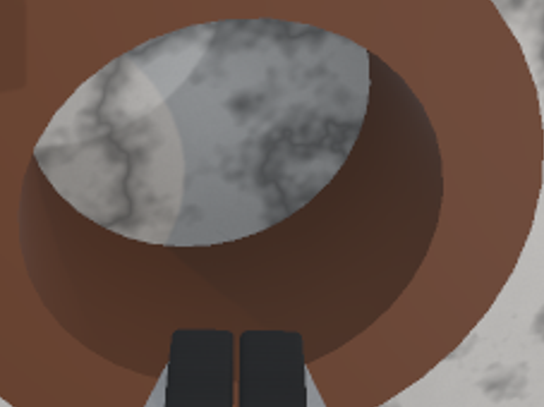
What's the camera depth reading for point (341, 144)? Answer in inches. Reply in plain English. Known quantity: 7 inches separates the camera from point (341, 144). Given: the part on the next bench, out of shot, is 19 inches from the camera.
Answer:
No need to estimate: it's 7 inches.
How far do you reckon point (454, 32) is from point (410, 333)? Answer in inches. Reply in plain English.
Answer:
Straight line: 2 inches.
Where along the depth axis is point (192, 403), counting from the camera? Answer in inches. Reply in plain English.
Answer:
4 inches from the camera.
